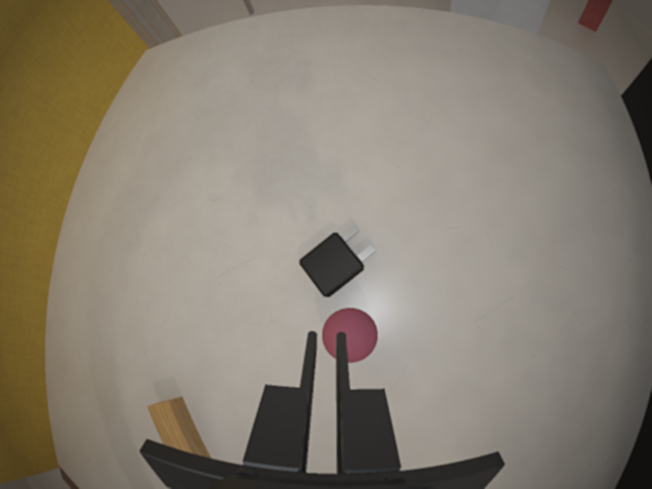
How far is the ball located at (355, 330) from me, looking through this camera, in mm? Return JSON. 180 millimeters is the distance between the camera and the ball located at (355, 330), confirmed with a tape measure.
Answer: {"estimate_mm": 180}
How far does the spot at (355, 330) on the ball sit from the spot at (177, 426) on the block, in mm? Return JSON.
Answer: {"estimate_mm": 211}
